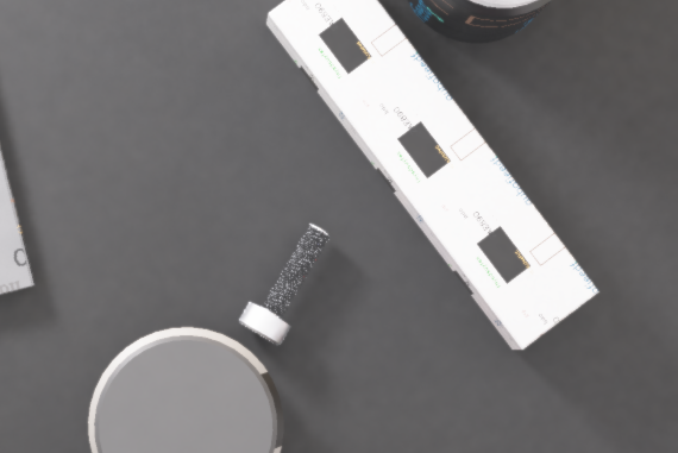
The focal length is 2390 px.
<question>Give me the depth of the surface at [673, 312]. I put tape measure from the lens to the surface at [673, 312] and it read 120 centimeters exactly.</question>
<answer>120 centimeters</answer>
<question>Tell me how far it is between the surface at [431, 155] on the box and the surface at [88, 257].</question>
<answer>18 centimeters</answer>
